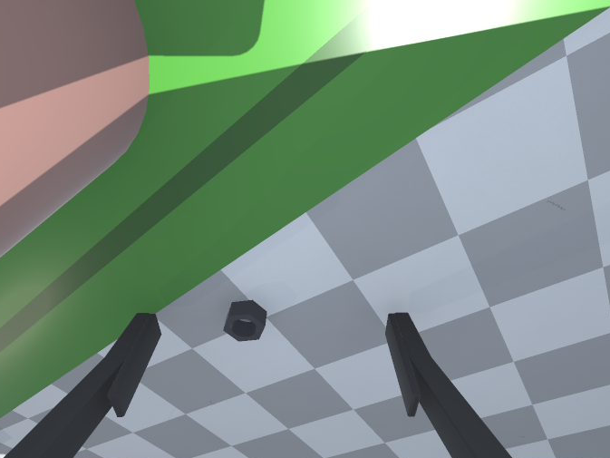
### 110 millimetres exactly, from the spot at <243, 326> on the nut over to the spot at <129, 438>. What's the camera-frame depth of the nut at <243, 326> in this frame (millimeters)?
122

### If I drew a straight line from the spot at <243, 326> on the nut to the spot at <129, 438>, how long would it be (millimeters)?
110

